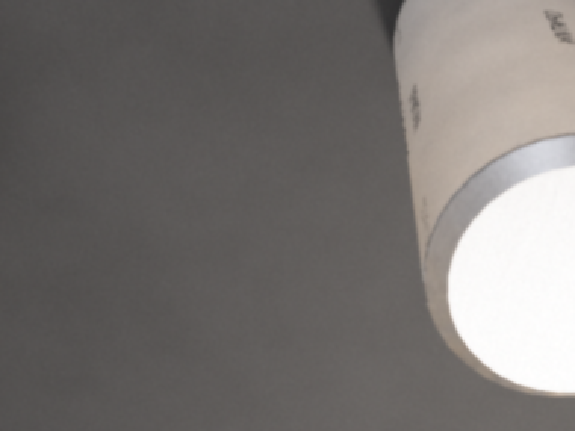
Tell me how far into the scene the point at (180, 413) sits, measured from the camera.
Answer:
about 39.6 cm
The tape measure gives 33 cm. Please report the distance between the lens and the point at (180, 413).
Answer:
33 cm
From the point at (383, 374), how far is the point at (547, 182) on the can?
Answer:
about 15.6 cm
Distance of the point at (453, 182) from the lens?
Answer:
about 18.3 cm
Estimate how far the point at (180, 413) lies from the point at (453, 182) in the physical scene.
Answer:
about 16.6 cm
